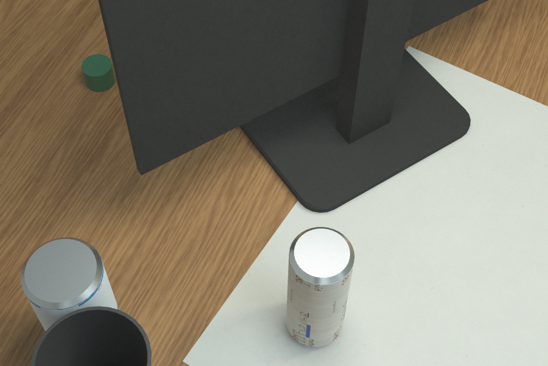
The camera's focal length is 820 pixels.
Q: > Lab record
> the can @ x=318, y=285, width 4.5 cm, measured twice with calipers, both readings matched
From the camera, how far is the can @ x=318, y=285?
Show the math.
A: Real size ~ 4.5 cm (as stated)
Edge pixels: (287, 285), (349, 288)
Size in pixels = sqrt((349 - 287)**2 + (288 - 285)**2) = 62 px
Distance from the camera = focal length * real size / size in pixels = 820 * 4.5 / 62 = 59.5 cm
